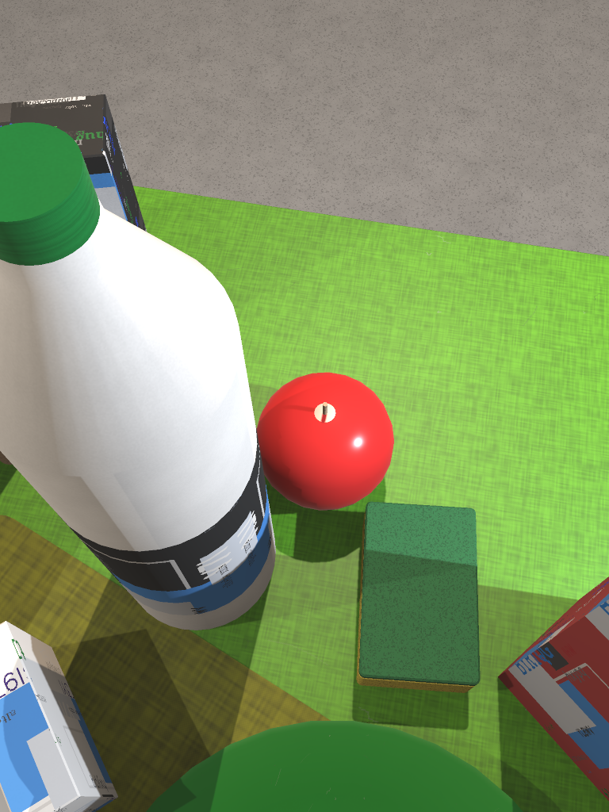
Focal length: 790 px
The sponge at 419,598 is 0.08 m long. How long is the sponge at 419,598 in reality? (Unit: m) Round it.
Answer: 0.08 m.
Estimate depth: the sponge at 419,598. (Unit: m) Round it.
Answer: 0.34 m.
